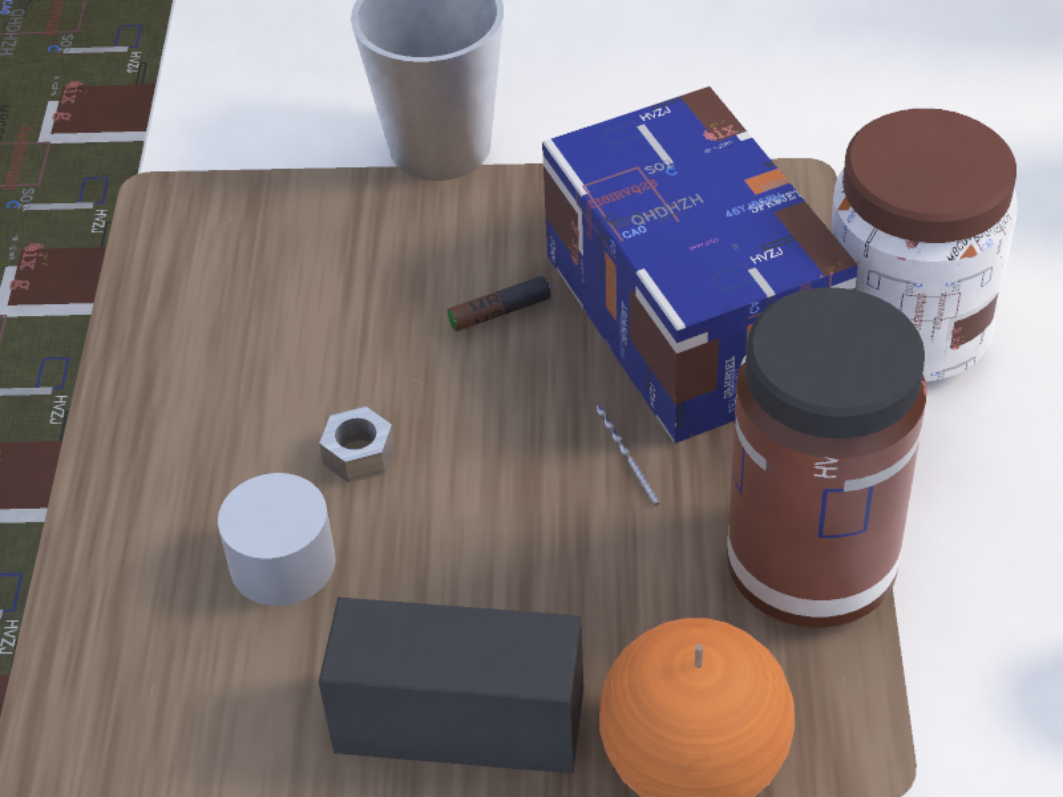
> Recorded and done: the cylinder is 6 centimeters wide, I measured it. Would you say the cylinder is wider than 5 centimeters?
yes
